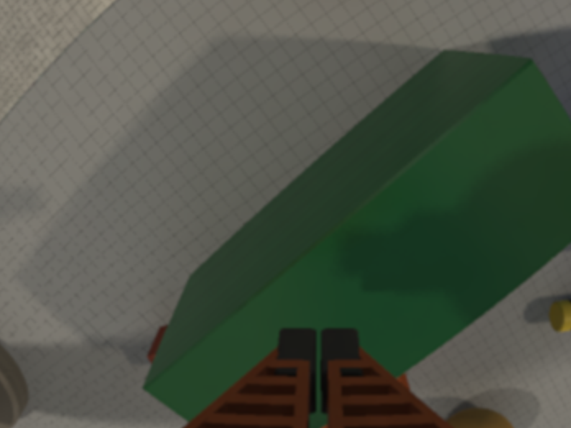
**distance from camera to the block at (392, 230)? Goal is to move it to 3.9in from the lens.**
It's roughly 5.4in from the lens.

